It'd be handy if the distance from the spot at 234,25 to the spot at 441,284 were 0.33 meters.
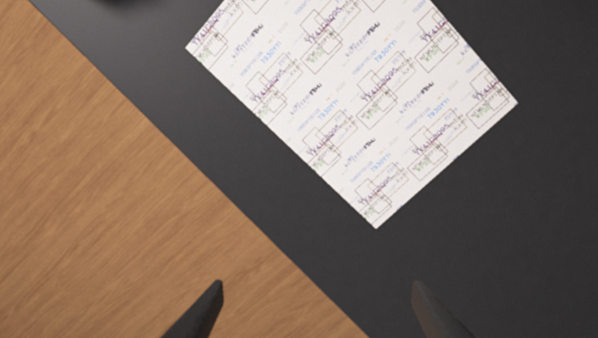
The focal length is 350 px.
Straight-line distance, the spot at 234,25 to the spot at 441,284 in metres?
0.393
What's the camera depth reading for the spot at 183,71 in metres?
0.385
